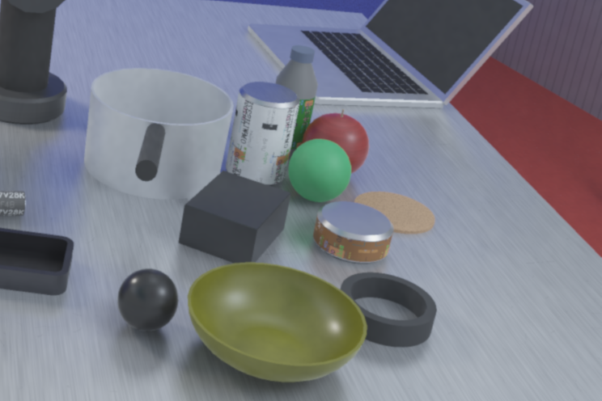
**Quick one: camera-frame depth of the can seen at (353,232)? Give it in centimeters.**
121.9 cm.

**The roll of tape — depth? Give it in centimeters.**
116.1 cm.

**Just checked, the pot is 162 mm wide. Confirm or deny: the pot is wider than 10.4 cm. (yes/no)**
Yes.

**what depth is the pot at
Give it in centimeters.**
127.9 cm.

